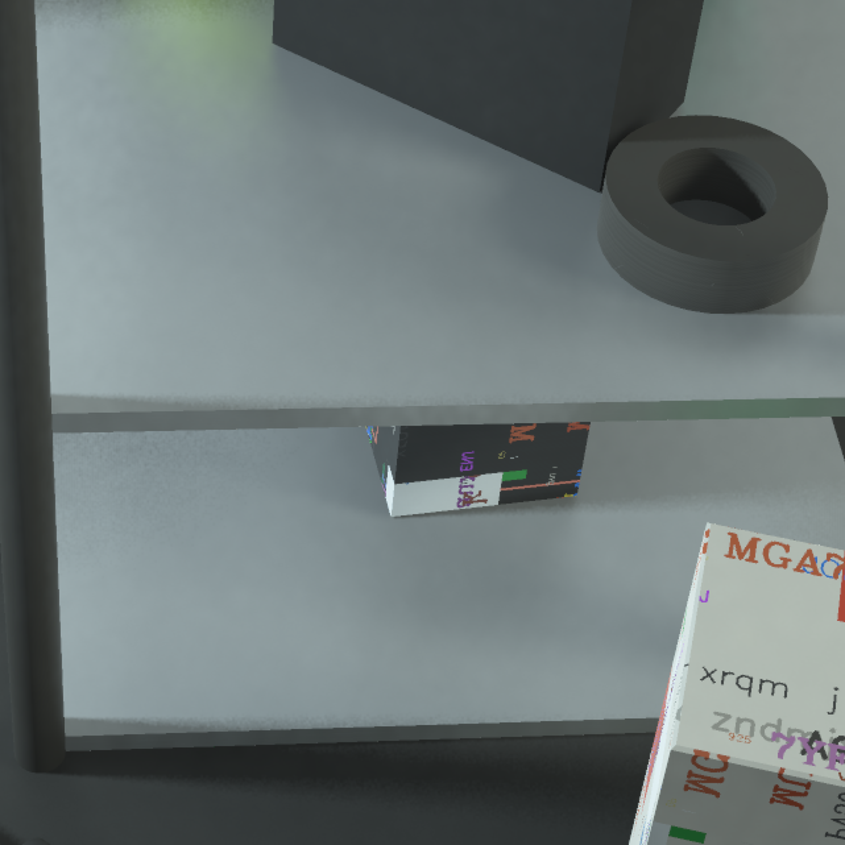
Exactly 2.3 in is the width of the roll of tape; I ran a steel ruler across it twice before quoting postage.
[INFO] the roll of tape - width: 2.3 in
